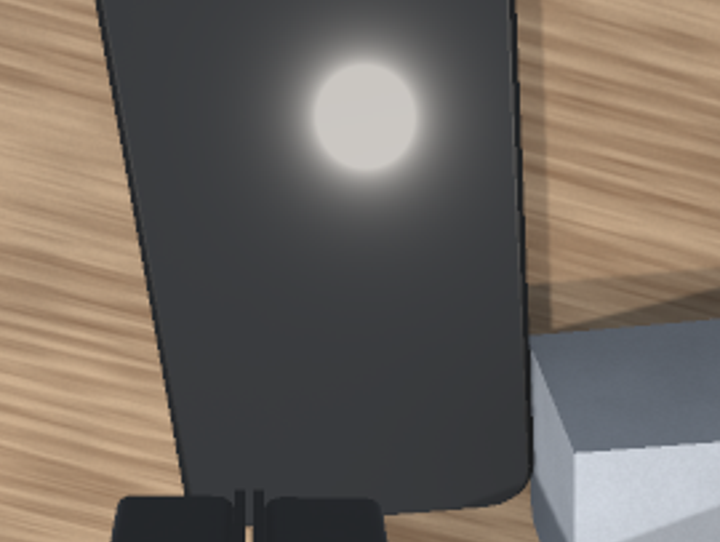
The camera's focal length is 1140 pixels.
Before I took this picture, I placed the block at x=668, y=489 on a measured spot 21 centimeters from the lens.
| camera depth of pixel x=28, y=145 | 22 centimeters |
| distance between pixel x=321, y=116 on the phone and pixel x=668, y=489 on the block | 9 centimeters |
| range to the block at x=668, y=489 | 21 centimeters |
